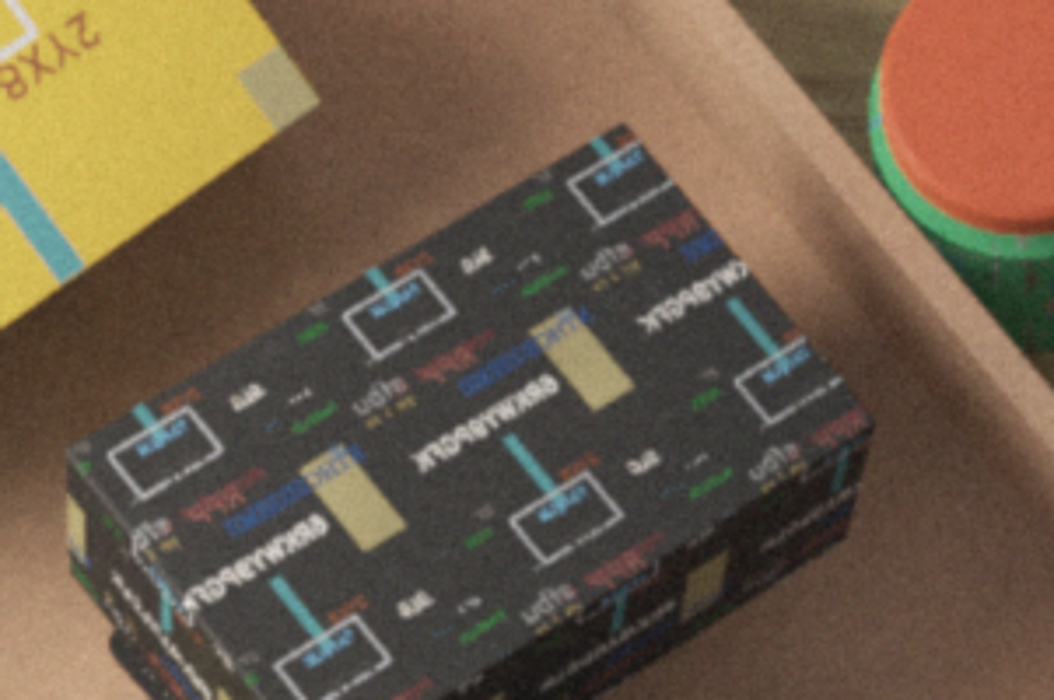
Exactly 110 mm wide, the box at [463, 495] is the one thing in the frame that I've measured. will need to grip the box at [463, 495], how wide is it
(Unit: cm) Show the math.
True size ≈ 11.0 cm (as stated)
There's nothing to calculate: the width is 11.0 cm.
